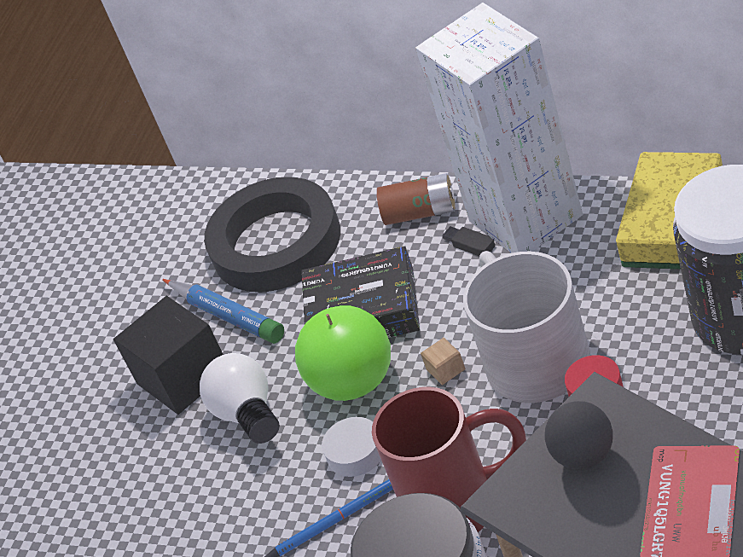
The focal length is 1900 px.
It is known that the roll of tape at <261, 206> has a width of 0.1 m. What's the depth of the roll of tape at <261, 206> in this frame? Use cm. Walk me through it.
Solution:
Actual span = 10.0 cm (your figure)
Opposite edges: (211, 260), (334, 208)
Span in the image = sqrt((334 - 211)^2 + (260 - 208)^2) = 134 px
Depth = focal length * actual span / span in the image = 1900 * 10.0 / 134 = 141.8 cm
